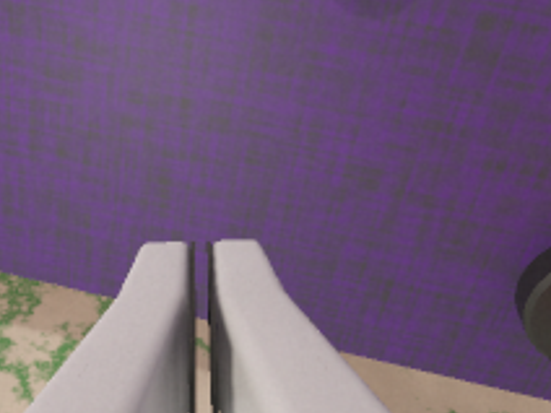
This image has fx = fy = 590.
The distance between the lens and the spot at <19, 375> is 623 mm.
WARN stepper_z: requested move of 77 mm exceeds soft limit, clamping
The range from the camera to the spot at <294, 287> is 398 mm.
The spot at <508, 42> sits 298 mm from the camera.
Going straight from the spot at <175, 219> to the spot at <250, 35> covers 132 mm.
